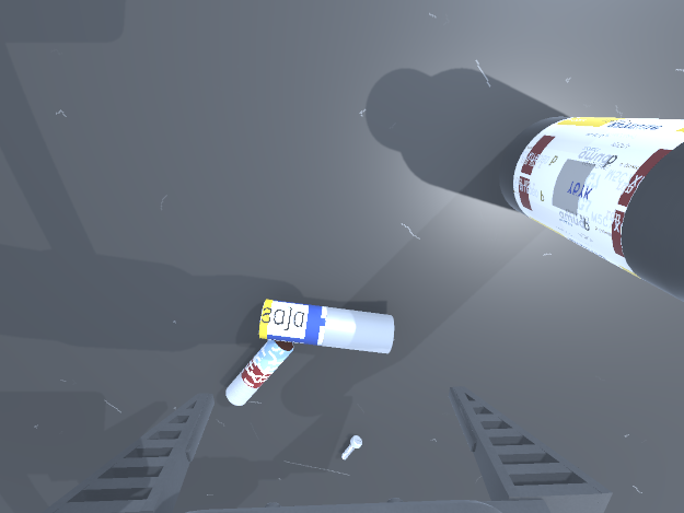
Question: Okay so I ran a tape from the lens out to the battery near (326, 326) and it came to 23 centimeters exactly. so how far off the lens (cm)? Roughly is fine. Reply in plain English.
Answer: That's given as 23 centimeters.

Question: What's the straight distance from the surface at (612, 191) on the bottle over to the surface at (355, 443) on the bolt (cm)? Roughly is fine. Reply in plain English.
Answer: I get 26 centimeters.

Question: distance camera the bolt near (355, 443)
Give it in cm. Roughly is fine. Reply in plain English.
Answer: Depth: 29 centimeters.

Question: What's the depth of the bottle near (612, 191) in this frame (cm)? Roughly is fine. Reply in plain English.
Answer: 13 centimeters.

